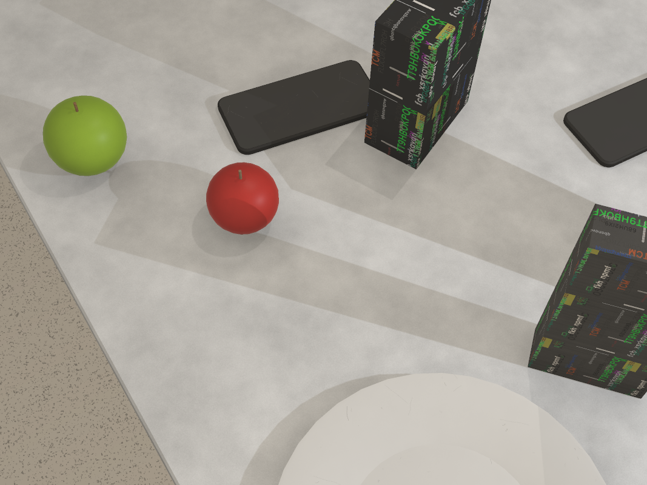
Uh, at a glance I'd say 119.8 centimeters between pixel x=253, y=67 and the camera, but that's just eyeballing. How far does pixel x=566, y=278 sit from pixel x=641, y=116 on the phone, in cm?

30.7

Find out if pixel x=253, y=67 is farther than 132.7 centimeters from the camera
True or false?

false

